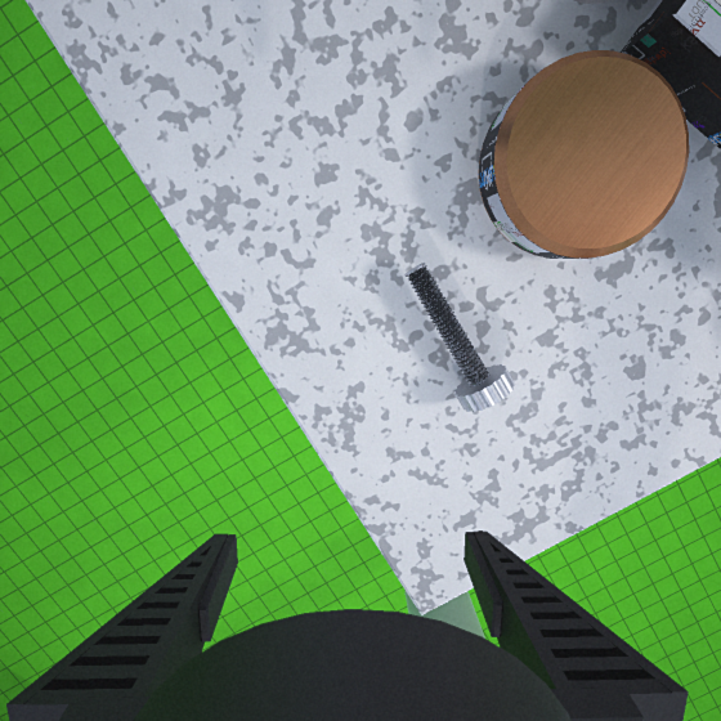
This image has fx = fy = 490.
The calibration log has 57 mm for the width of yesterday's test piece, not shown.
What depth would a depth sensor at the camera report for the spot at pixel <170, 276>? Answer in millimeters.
882 mm

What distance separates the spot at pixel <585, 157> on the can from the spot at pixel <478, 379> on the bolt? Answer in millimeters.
108 mm

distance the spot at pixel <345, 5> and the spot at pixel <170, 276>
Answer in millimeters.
734 mm

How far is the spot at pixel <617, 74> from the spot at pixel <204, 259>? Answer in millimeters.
201 mm

